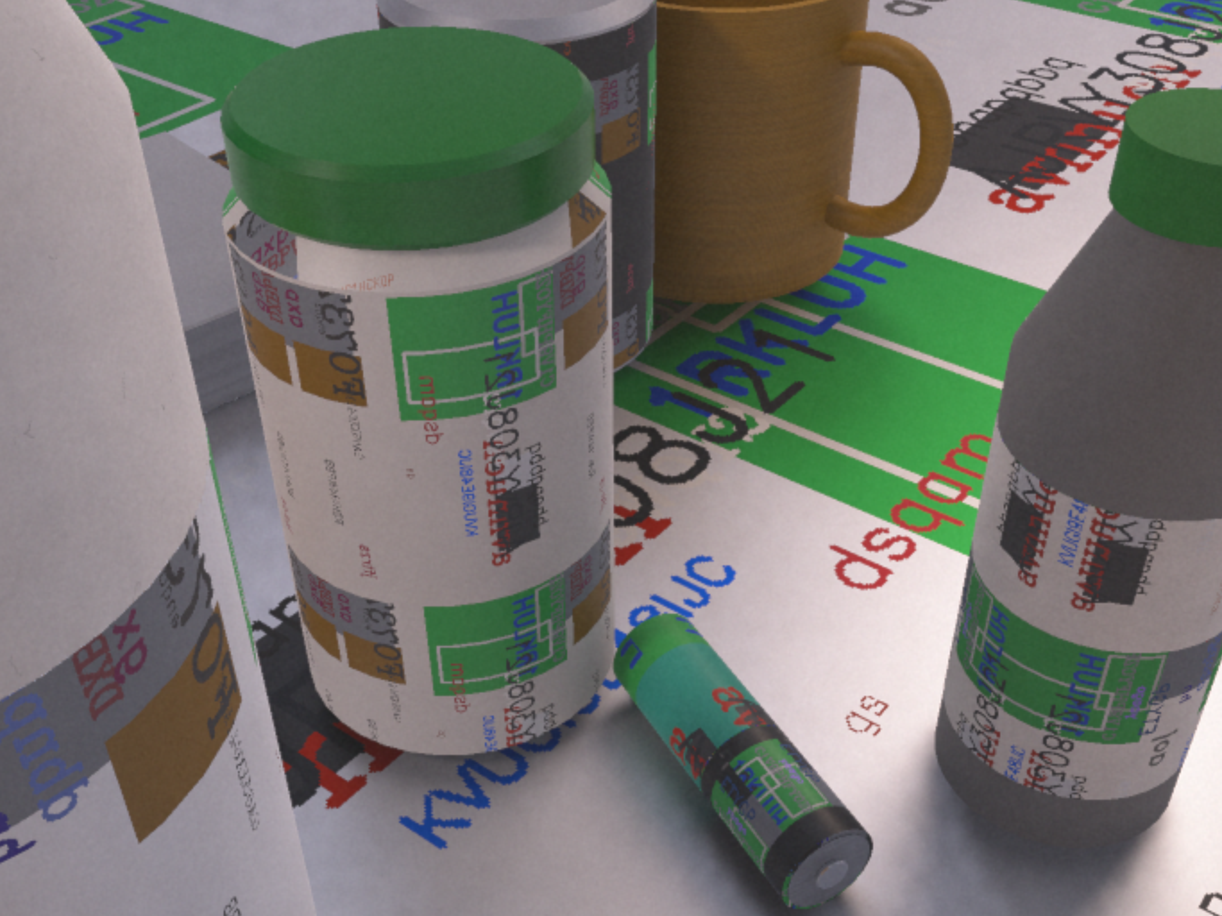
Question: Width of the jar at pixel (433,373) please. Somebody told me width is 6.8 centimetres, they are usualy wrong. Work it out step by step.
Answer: Depth: about 27.1 cm
Endpoints: (256, 394), (610, 387)
Size in the image = sqrt((610 - 256)^2 + (394 - 387)^2) = 354 px
Focal length: about 1450 px
Physical size = depth * size in the image / focal length = 27.1 * 354 / 1450 = 6.6 cm
